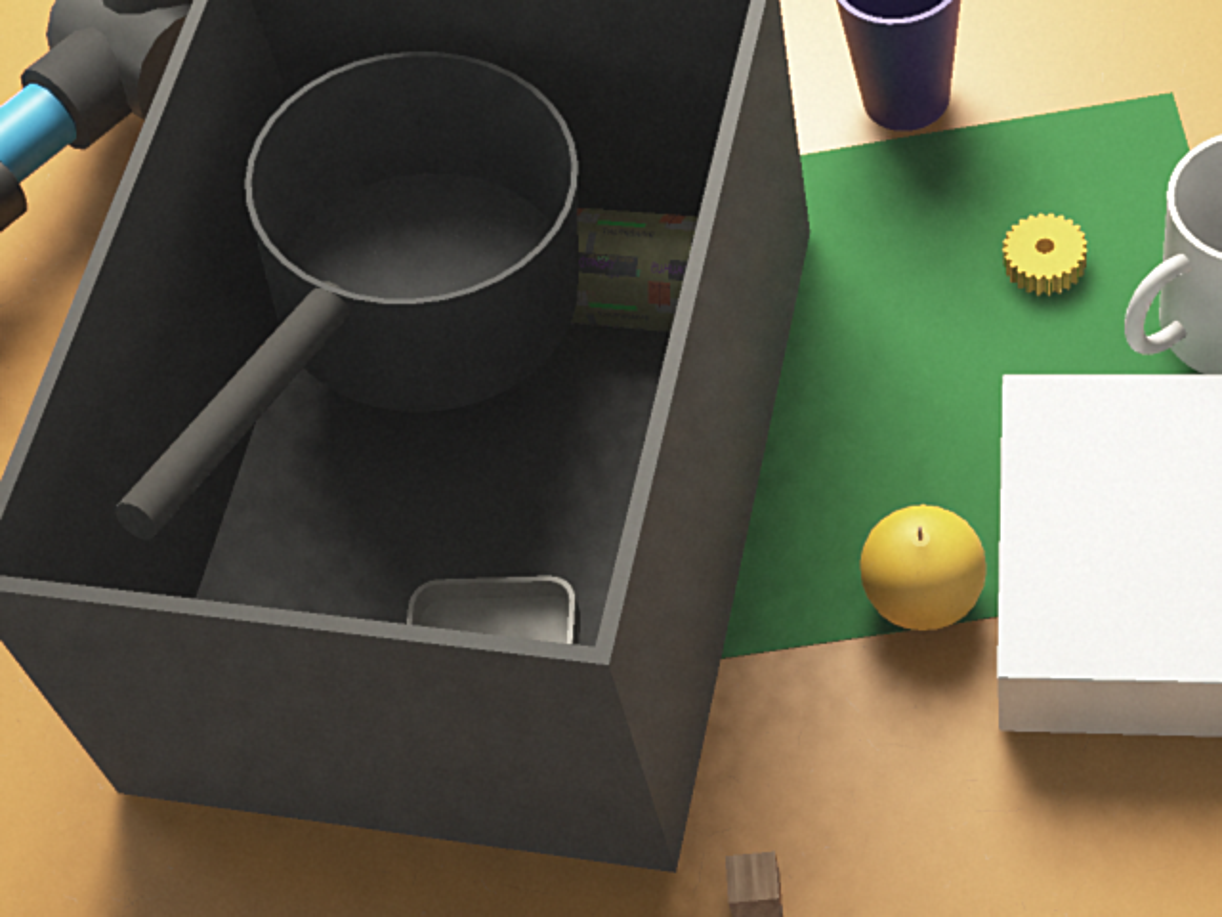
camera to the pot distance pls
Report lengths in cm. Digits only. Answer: 130.7
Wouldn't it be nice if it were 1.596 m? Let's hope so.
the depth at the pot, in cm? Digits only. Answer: 130.7
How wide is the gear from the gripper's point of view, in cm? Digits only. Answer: 4.4
